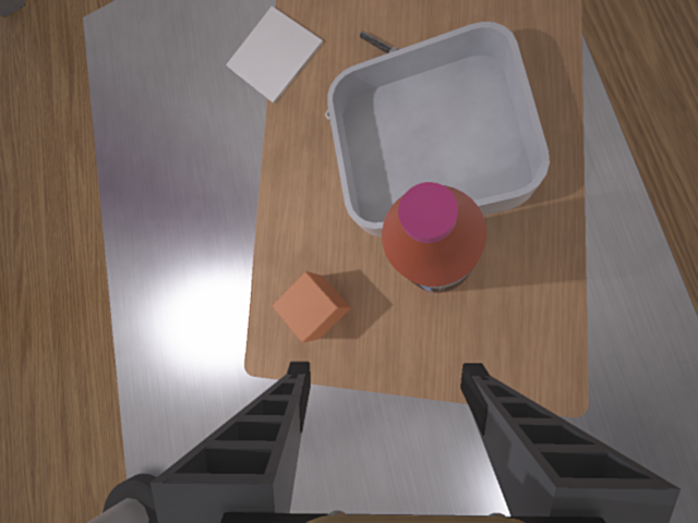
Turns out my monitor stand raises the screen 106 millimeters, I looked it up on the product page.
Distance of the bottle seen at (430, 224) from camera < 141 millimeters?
No.
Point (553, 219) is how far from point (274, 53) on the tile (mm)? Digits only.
395
